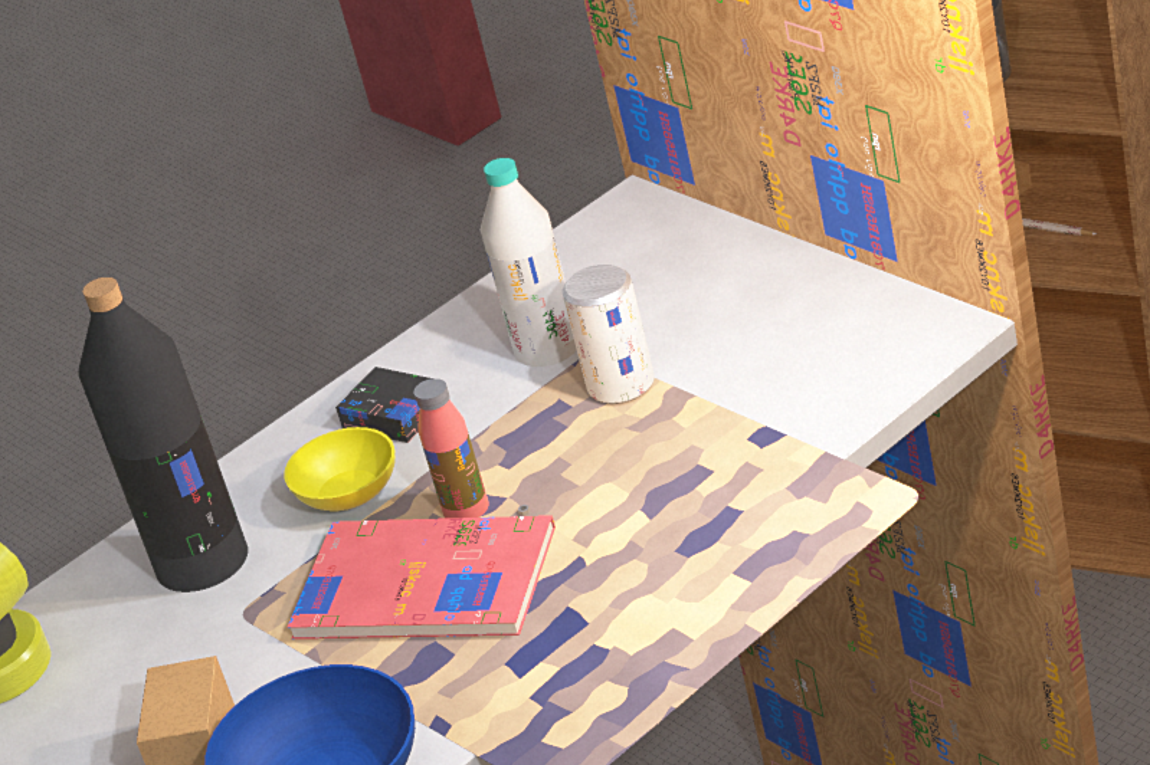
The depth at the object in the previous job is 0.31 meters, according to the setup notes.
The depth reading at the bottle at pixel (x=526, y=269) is 2.72 meters.
